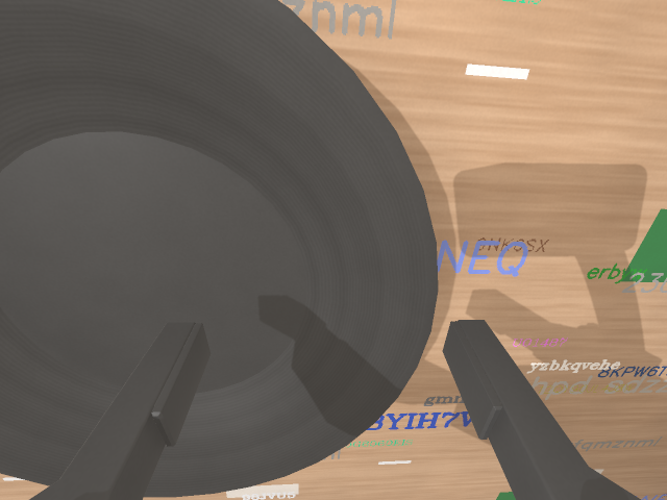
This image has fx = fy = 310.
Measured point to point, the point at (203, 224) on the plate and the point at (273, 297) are 1.4 inches apart.
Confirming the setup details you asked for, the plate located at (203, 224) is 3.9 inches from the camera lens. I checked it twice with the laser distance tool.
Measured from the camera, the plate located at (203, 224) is 3.9 inches away.
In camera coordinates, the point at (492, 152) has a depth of 3.9 inches.
